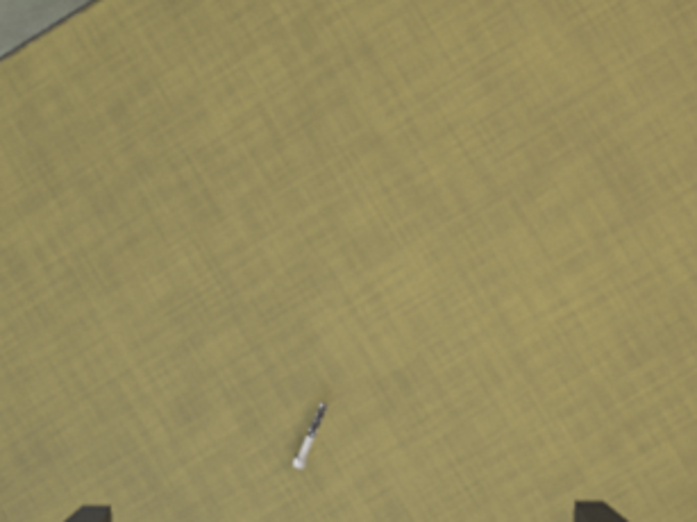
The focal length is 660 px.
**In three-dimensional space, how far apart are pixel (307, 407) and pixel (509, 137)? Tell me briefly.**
Approximately 11 cm.

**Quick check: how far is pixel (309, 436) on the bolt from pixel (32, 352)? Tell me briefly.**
Estimated: 10 cm.

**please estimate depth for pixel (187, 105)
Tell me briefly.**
21 cm or so.

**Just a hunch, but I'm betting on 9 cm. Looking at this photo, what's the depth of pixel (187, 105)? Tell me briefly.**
Its depth is about 21 cm.

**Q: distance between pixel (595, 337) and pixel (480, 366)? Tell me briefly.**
Roughly 4 cm.

